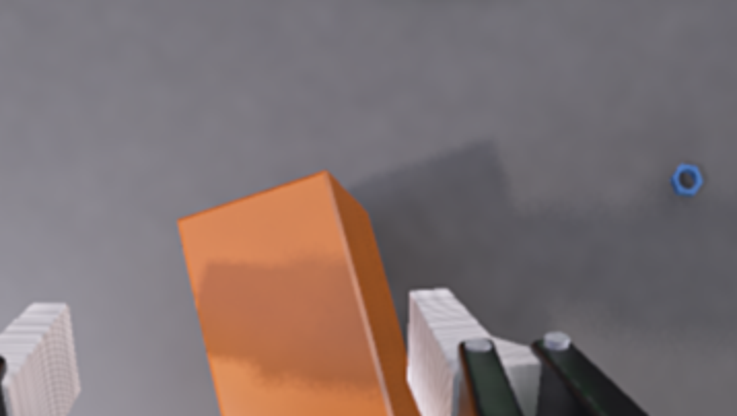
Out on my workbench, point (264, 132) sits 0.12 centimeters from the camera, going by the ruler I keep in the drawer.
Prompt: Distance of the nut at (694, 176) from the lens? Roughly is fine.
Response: 23 centimeters.

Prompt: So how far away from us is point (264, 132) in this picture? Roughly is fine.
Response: 0.12 centimeters can't be right. It looks like about 26 centimeters.

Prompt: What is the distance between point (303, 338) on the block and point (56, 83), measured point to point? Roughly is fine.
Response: 18 centimeters.

